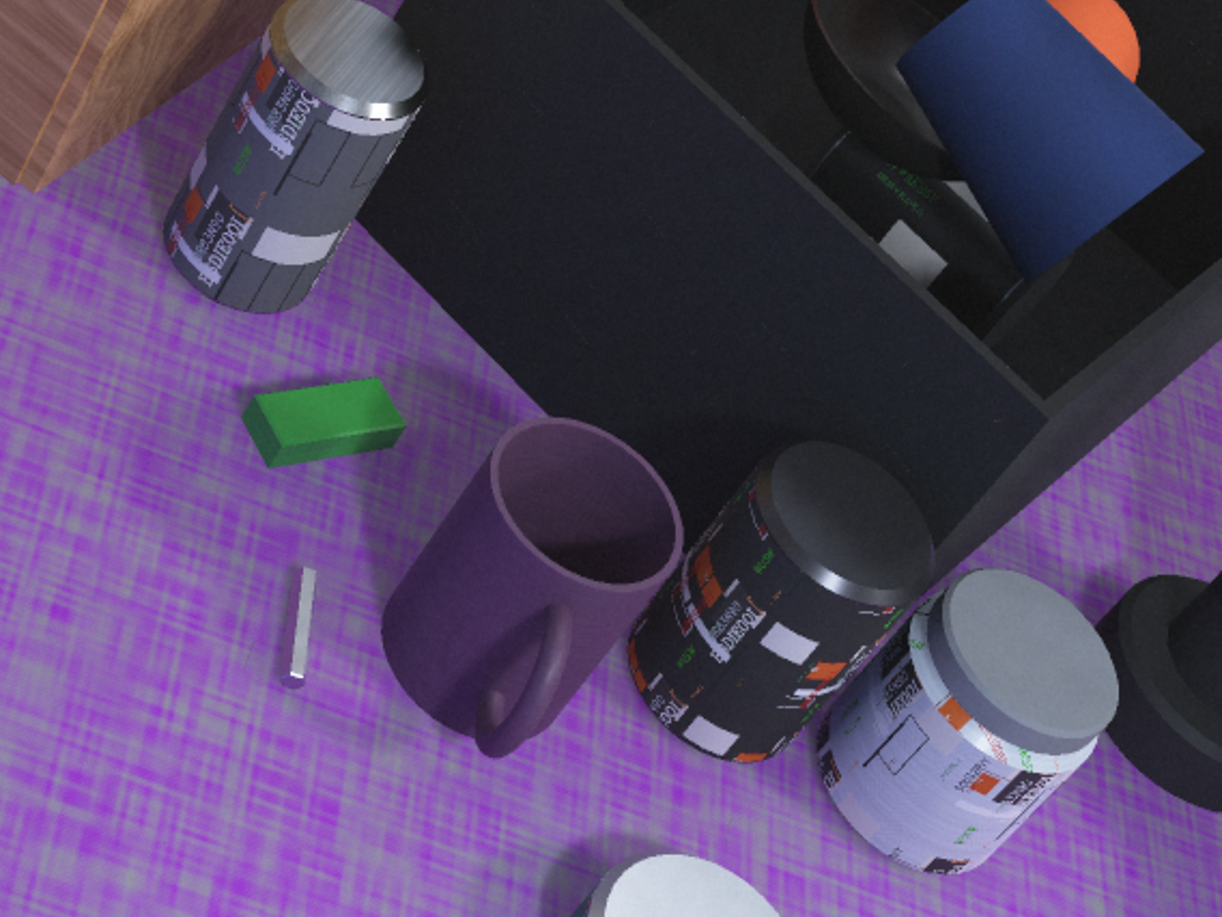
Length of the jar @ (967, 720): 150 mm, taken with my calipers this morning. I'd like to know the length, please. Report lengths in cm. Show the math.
True size ≈ 15.0 cm (given)
There's nothing to calculate: the length is 15.0 cm.
